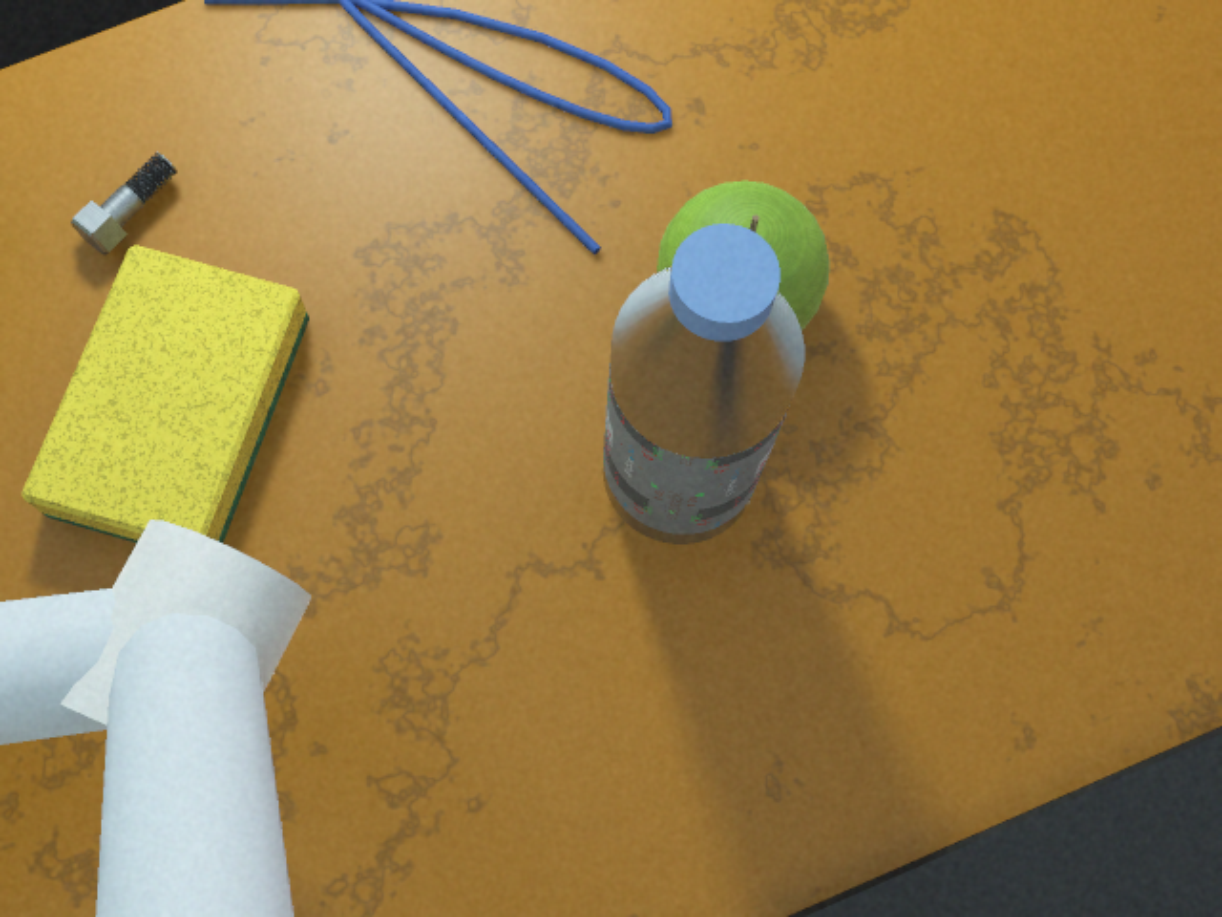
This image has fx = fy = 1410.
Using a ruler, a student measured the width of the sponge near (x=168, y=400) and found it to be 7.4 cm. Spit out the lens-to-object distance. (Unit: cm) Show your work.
Physical size ≈ 7.4 cm (your figure)
Edge pixels: (76, 366), (262, 438)
Size in pixels = √((262 - 76)² + (438 - 366)²) = 199 px
Depth = focal length · physical size / size in pixels = 1410 · 7.4 / 199 = 52.4 cm
